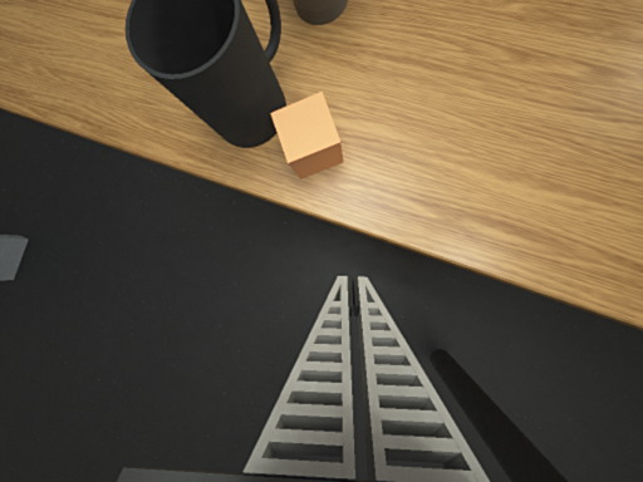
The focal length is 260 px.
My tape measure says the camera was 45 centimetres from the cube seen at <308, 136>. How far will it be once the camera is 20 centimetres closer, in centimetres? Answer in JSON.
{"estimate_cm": 25}
